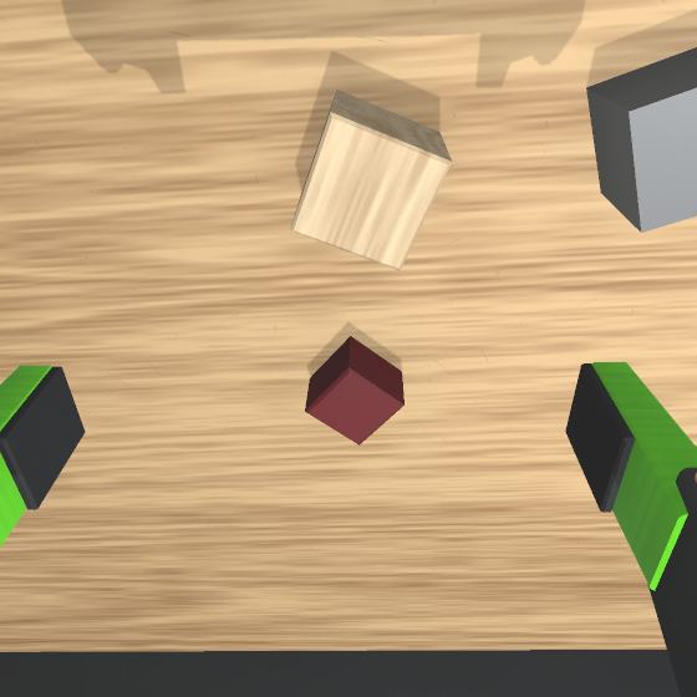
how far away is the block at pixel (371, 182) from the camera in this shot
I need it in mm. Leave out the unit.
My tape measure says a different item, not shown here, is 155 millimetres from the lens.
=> 193
